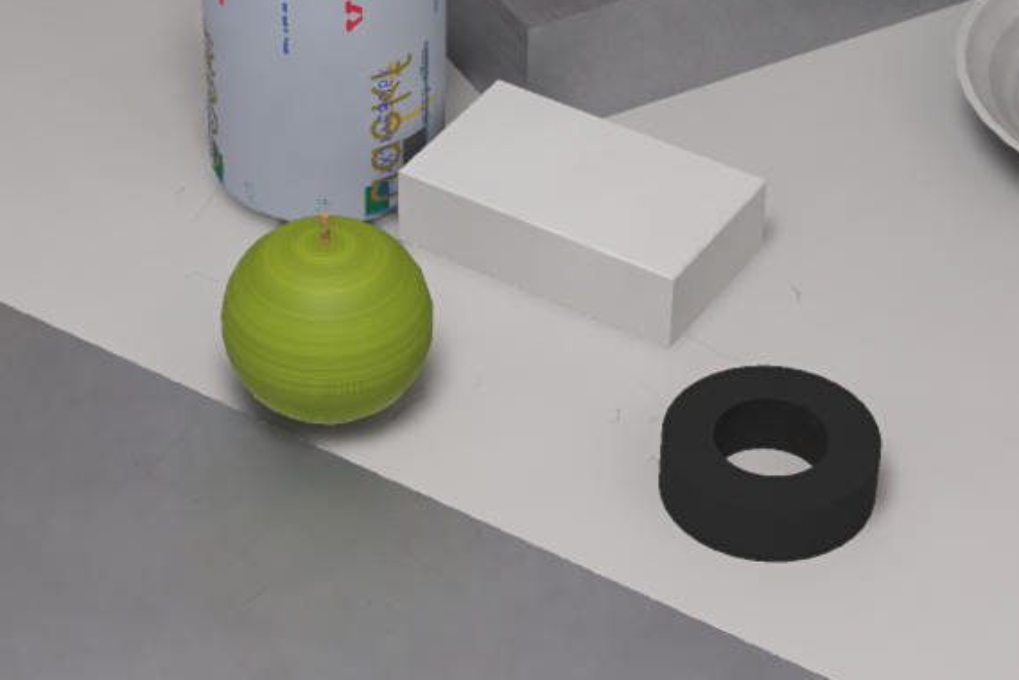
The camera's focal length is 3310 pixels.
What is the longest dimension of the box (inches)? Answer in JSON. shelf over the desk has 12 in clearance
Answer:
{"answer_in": 4}
